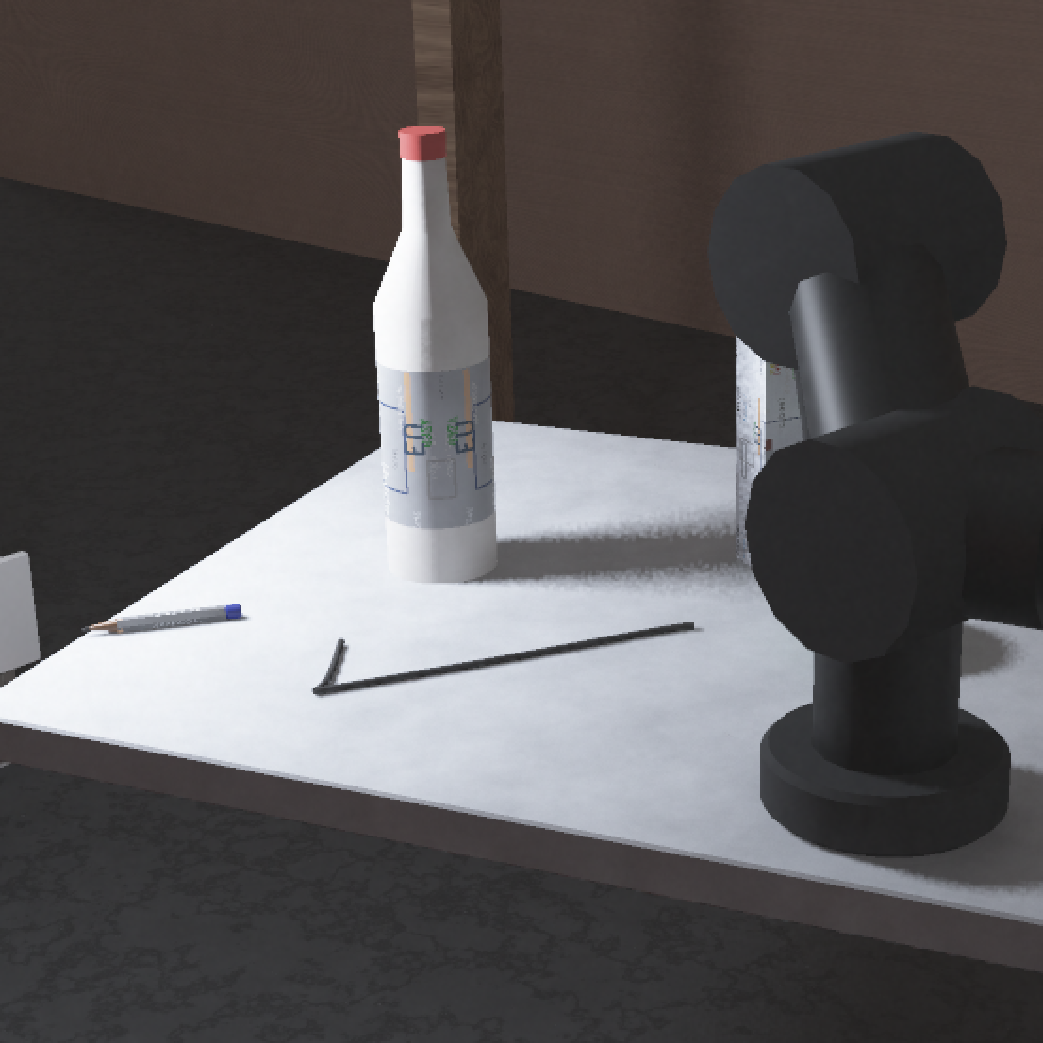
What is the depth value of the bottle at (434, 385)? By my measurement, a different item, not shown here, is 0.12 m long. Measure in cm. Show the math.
Physical span ≈ 30.5 cm
Edge pixels: (423, 126), (442, 582)
Span in the image = √((442 - 423)² + (582 - 126)²) = 456 px
Focal length ≈ 2230 px
Distance = focal length × physical span / span in the image = 2230 × 30.5 / 456 = 149.2 cm
